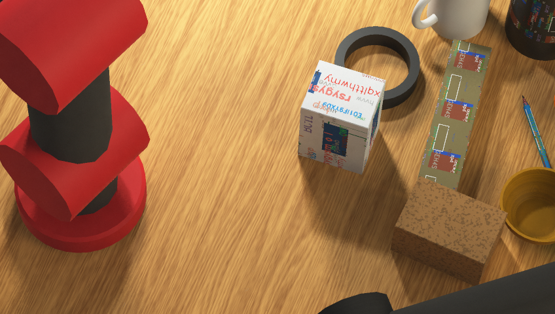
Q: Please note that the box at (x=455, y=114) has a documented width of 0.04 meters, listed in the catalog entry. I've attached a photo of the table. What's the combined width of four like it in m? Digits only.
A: 0.16
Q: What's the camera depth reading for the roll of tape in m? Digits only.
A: 1.84
